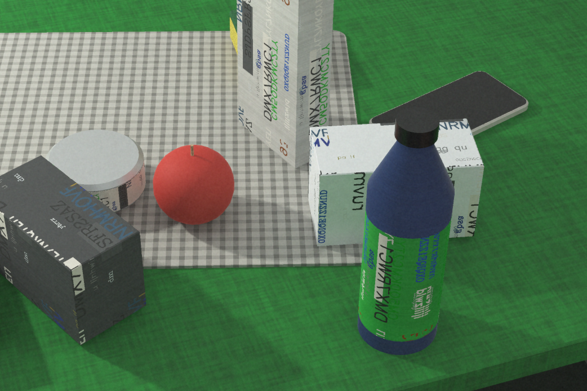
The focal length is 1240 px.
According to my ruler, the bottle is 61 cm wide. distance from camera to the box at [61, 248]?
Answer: Approx. 915 millimeters.
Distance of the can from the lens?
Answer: Approx. 1059 millimeters.
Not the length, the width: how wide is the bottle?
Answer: About 61 millimeters, going by the photo. Is 61 cm a typo?
